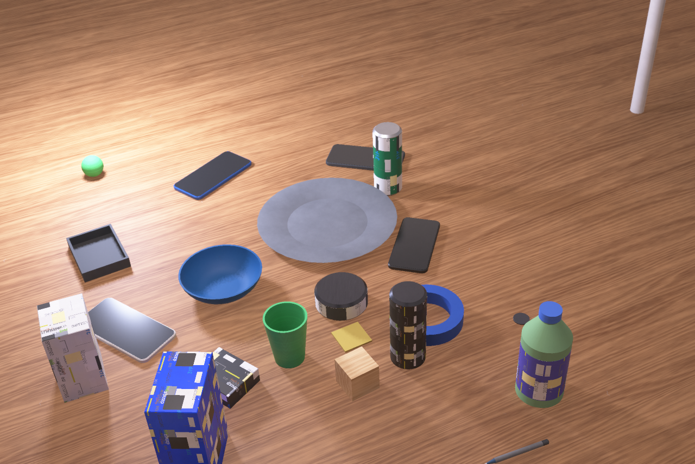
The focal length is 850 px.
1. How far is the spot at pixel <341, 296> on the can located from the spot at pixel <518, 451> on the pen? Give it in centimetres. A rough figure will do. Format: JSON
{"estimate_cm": 37}
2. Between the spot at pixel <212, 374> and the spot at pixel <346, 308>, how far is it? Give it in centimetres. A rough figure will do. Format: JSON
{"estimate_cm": 31}
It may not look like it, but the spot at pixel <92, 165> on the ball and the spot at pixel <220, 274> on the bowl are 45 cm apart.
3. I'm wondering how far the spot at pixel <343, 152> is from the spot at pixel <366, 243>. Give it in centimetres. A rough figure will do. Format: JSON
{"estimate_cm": 33}
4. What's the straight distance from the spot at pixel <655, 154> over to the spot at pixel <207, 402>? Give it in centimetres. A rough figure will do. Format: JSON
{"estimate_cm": 115}
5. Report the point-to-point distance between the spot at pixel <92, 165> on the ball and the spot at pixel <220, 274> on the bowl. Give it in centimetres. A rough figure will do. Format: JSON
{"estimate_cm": 45}
